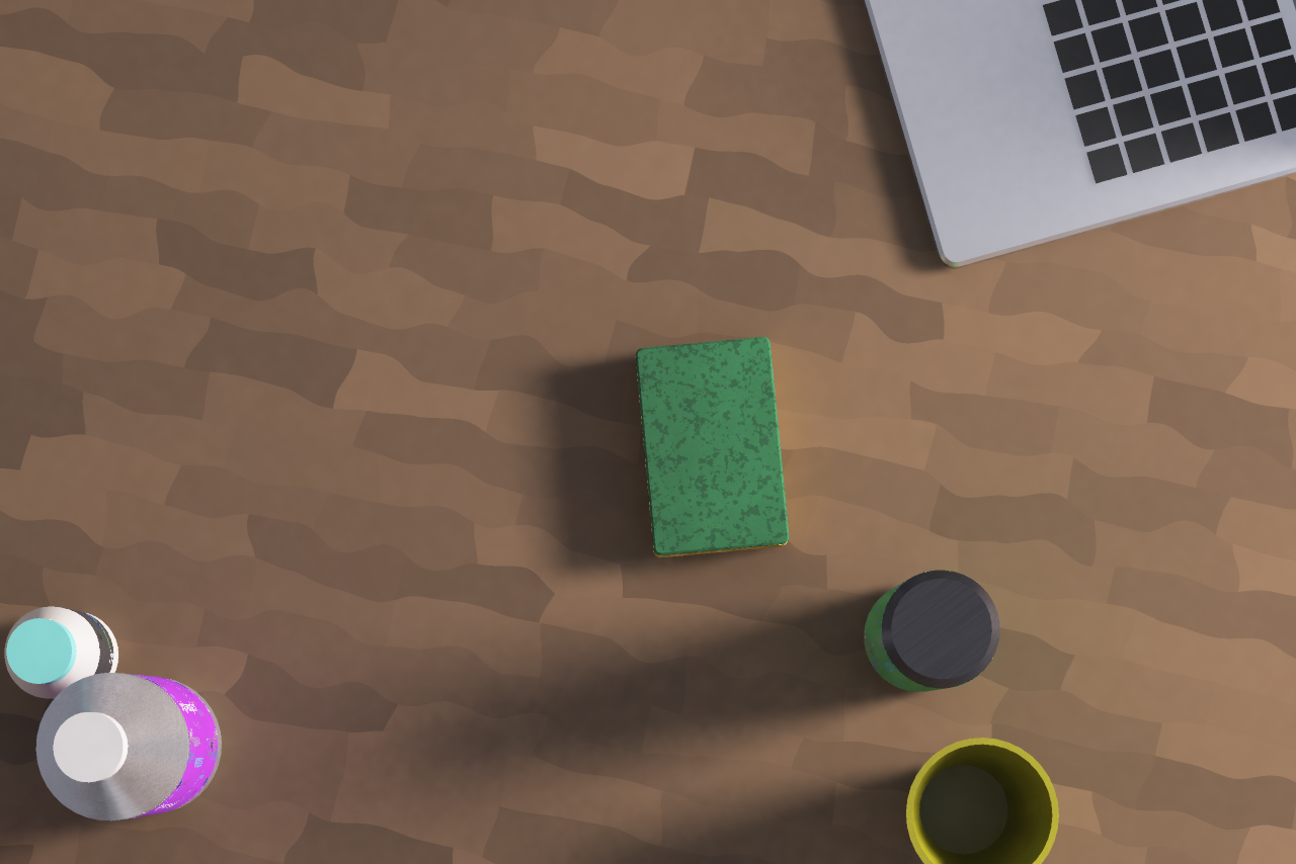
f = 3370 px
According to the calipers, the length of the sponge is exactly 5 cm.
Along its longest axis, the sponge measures 5 cm.
